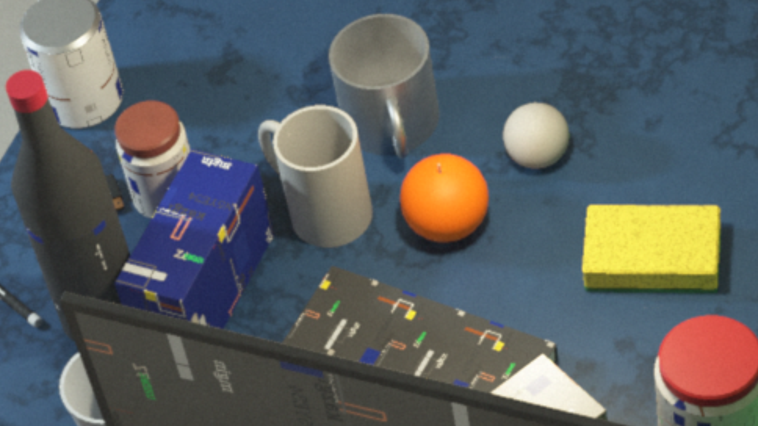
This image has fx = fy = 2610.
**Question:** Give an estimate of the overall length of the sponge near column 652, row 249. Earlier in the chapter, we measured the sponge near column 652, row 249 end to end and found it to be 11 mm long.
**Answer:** Roughly 11 cm. The 11 mm figure must have the wrong number or unit.

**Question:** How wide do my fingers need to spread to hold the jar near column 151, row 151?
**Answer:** About 6 cm.

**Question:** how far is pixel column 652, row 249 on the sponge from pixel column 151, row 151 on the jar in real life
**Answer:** About 43 cm.

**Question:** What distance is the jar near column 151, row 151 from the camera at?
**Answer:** About 224 cm.

